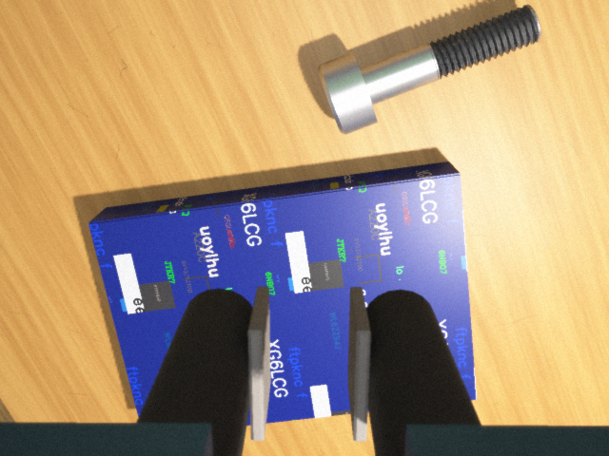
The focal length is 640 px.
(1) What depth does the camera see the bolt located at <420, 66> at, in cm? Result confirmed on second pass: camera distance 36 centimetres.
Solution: 36
